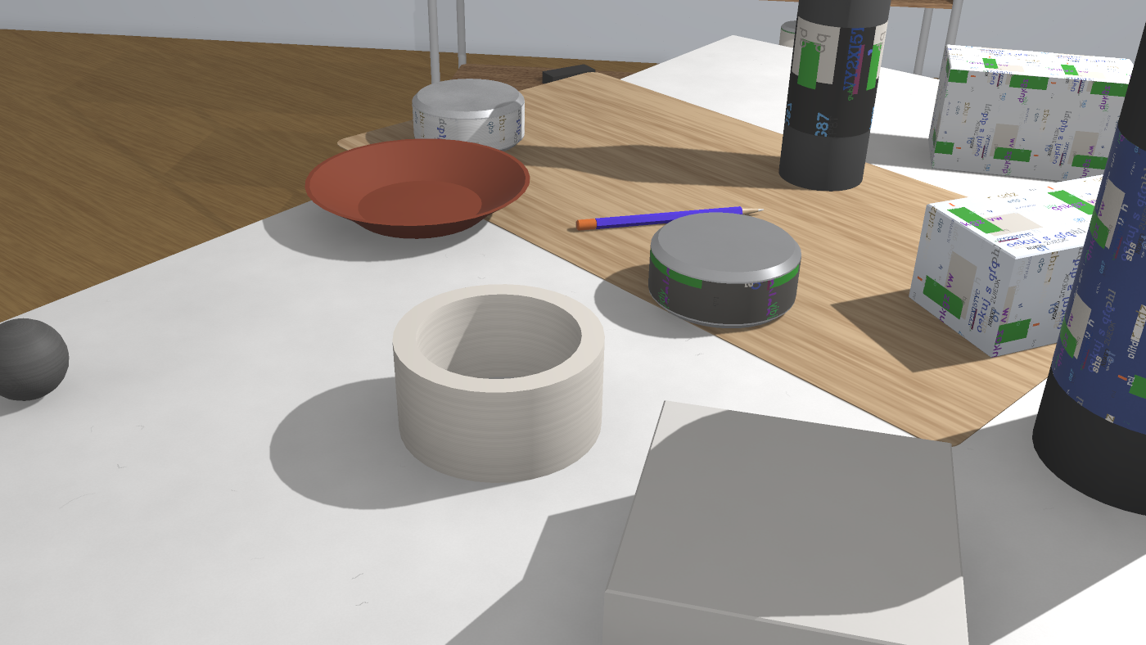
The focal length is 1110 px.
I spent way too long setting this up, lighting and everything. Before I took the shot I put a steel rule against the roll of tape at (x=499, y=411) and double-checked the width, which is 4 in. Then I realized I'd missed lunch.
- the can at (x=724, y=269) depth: 26 in.
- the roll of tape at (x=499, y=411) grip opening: 4 in.
